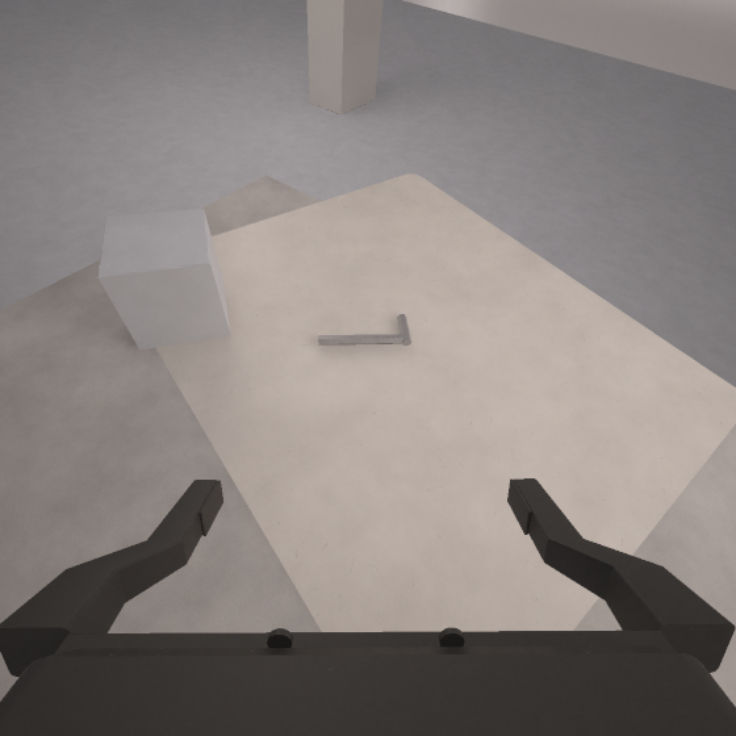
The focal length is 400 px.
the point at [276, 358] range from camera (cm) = 36.4
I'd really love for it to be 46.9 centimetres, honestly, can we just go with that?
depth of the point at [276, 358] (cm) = 36.4
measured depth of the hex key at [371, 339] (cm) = 37.7
